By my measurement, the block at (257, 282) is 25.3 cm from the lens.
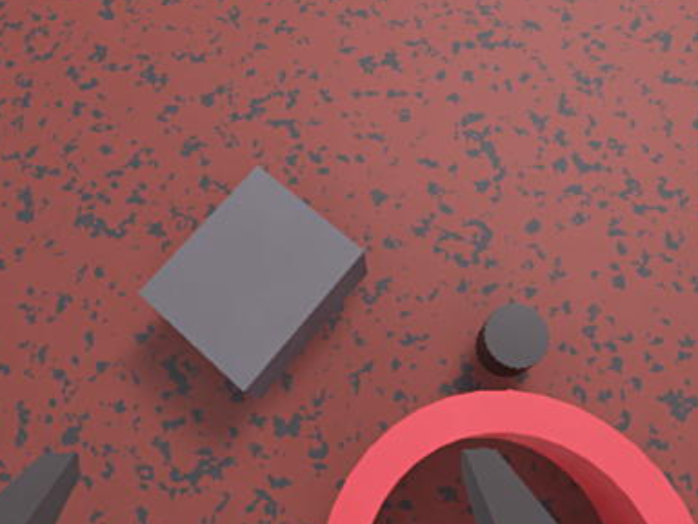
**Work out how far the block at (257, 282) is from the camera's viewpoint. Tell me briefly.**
25.3 cm from the camera.

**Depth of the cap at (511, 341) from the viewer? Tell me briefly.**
That's 24.6 cm.

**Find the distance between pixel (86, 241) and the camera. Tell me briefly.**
It's 29.6 cm away.

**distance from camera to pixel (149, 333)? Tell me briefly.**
That's 28.5 cm.

